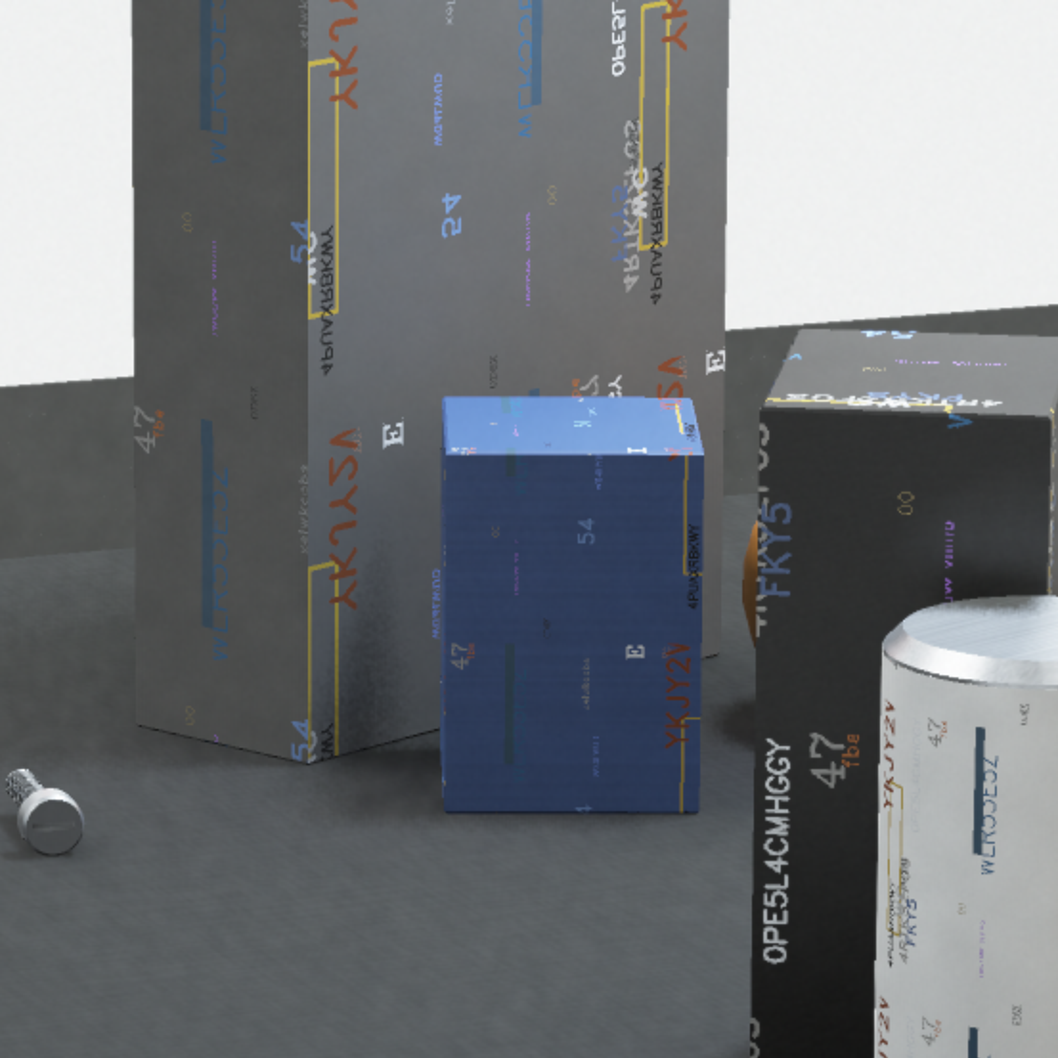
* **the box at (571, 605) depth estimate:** 1.9 m
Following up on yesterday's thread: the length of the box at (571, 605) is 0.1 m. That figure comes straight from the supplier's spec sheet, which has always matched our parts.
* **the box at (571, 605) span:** 0.1 m
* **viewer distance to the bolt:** 1.8 m
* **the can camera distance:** 1.5 m
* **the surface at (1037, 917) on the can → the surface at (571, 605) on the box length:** 0.3 m
